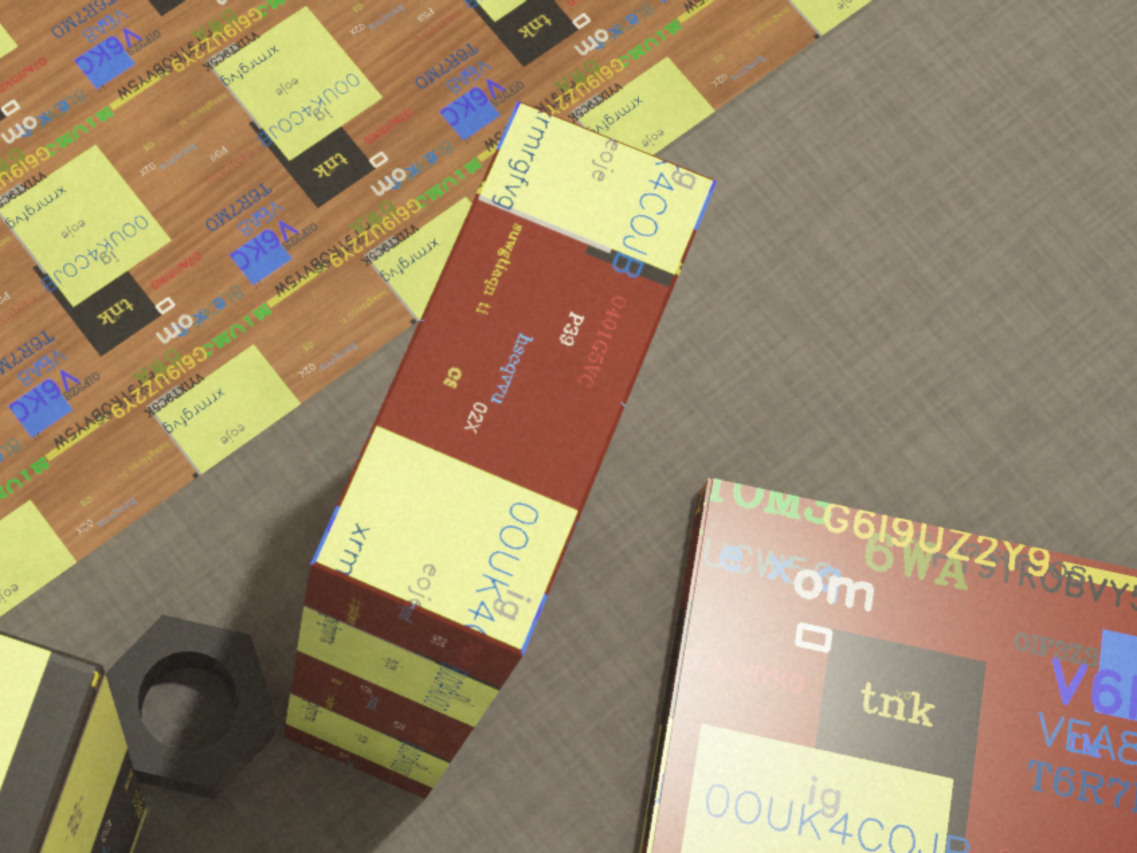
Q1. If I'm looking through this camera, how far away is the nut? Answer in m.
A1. 0.493 meters

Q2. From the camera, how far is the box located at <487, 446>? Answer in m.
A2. 0.347 meters

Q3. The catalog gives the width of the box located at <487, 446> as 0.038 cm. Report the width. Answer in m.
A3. That 0.038 cm doesn't fit this picture. I'd estimate 0.038 meters.

